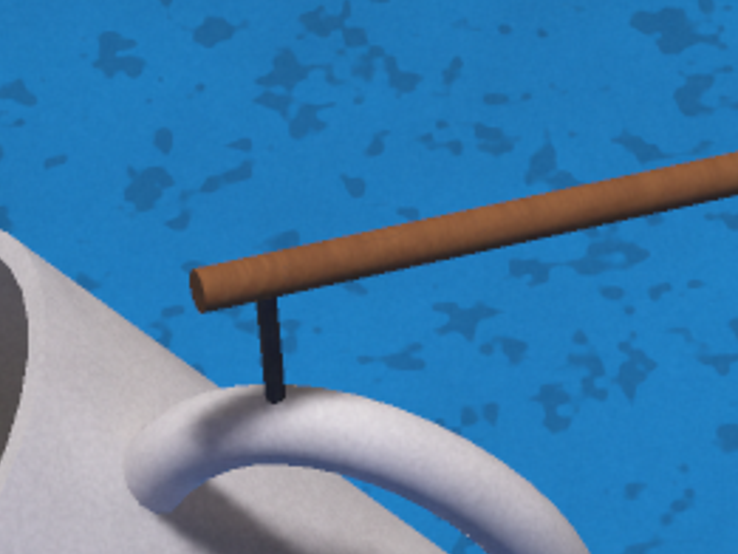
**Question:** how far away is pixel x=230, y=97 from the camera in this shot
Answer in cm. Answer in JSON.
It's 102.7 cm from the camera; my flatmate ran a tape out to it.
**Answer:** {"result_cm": 102.7}

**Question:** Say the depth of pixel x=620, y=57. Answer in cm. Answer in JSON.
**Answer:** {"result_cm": 103.1}

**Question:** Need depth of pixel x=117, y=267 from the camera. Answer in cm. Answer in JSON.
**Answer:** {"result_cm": 99.1}

